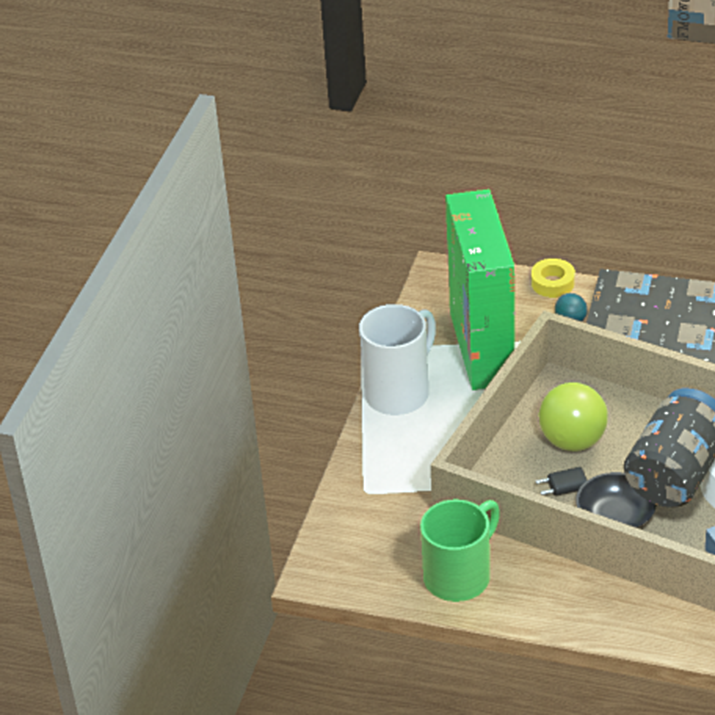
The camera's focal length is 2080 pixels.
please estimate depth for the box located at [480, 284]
2.46m
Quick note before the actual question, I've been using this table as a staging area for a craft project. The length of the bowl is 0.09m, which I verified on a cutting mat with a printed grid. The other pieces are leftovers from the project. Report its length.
0.09m
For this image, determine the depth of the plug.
2.47m
